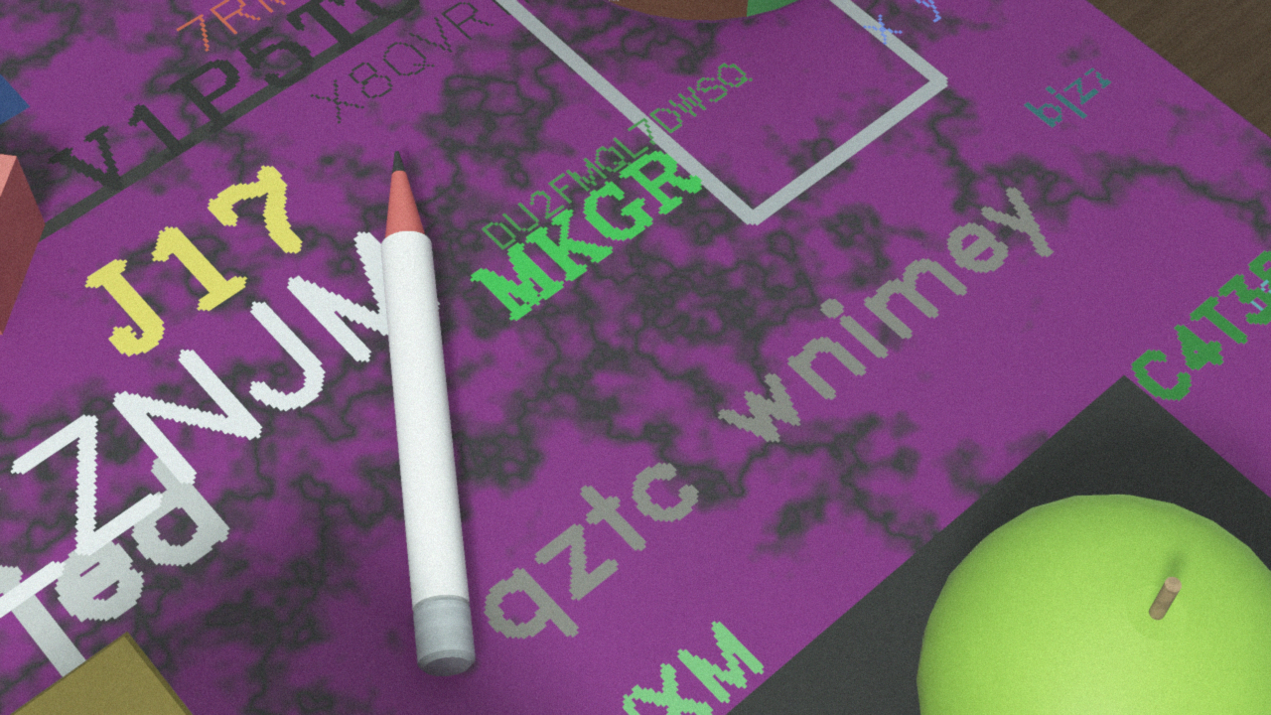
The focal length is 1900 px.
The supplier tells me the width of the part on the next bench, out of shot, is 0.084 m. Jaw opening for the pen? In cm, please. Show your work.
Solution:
Distance from the camera ≈ 36.9 cm
Edges: (396, 416), (448, 411)
Size in the image = √((448 − 396)² + (416 − 411)²) = 52 px
Physical size = distance from the camera × size in the image / focal length = 36.9 × 52 / 1900 = 1.0 cm
